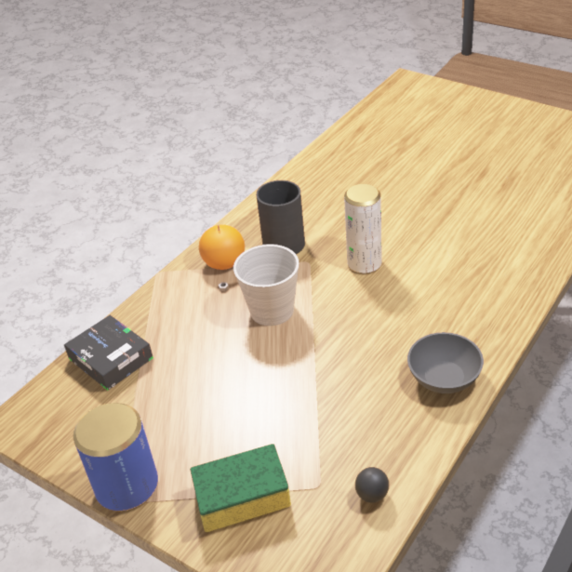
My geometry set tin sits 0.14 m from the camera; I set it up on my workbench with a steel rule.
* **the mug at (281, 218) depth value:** 1.255 m.
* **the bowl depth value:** 1.121 m.
